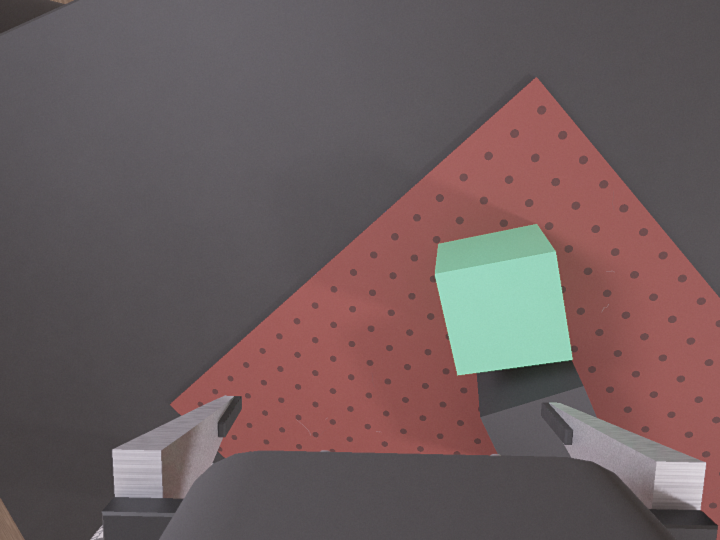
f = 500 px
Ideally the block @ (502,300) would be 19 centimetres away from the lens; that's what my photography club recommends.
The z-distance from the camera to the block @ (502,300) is 23 centimetres.
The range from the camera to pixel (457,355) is 24 centimetres.
